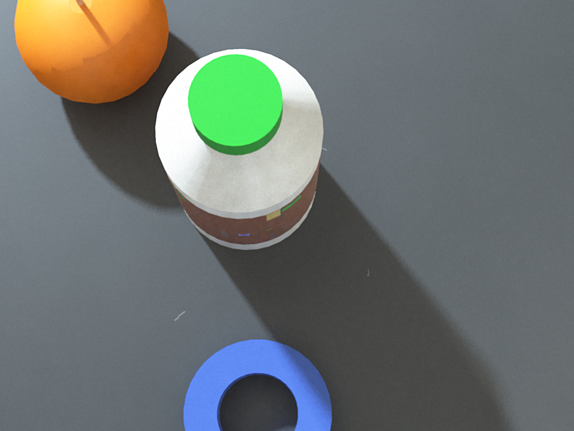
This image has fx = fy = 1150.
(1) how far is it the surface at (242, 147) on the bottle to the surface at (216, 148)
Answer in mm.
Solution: 11
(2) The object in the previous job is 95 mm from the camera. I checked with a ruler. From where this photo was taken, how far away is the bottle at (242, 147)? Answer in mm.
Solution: 362
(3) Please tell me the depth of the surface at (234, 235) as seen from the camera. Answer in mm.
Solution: 446
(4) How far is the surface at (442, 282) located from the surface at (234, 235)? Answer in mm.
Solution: 93
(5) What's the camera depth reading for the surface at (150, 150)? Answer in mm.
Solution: 489
